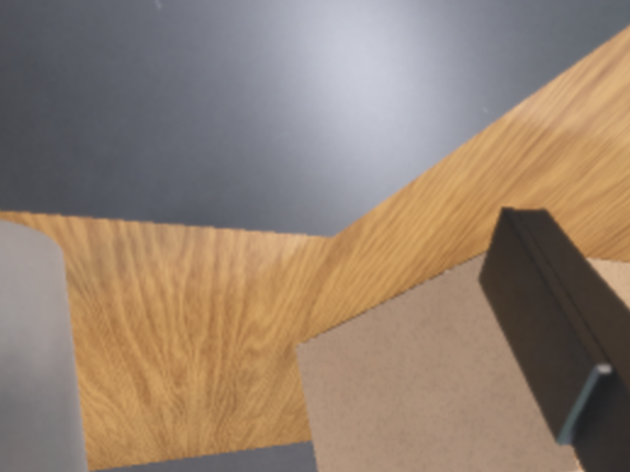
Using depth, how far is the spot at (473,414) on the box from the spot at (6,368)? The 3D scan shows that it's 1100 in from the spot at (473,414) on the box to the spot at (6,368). I think there's been a mix-up: it looks like 5.5 in, not 1100 in.
